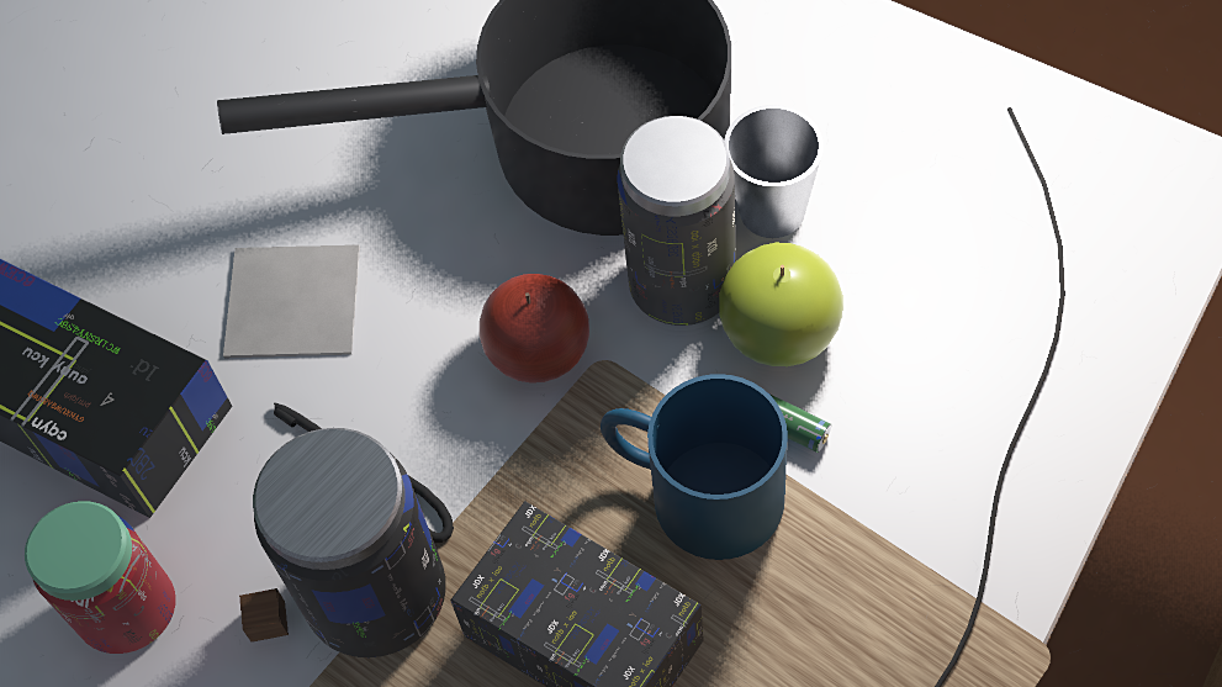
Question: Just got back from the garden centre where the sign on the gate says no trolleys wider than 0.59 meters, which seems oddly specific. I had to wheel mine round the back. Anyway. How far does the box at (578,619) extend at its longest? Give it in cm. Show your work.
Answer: Depth ≈ 110.1 cm
Endpoints: (481, 558), (677, 678)
Span in the image = sqrt((677 - 481)^2 + (678 - 558)^2) = 230 px
Focal length ≈ 1850 px
True span = depth * span in the image / focal length = 110.1 * 230 / 1850 = 13.7 cm
